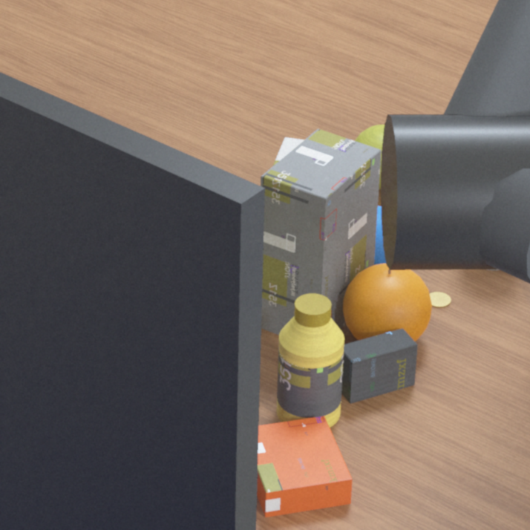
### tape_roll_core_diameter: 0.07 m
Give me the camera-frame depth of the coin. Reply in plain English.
Seen from the camera, the coin lies at a depth of 1.93 m.

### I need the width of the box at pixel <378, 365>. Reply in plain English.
The physical width of the box at pixel <378, 365> comes out to 0.07 m.

